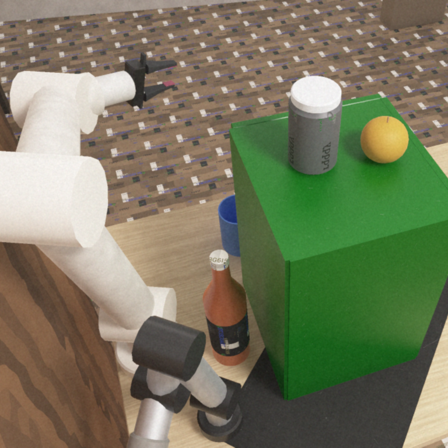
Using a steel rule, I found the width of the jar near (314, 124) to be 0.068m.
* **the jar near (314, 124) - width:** 0.068m
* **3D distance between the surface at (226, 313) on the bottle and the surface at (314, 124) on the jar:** 0.358m
